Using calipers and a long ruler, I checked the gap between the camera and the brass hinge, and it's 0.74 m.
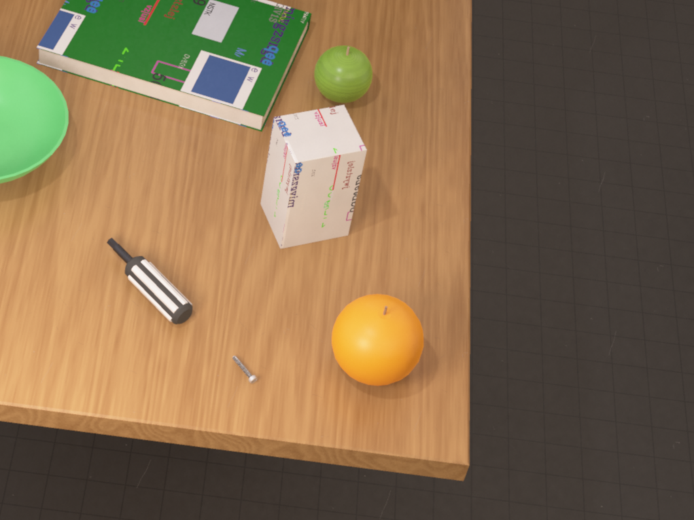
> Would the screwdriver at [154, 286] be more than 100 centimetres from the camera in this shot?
Yep.
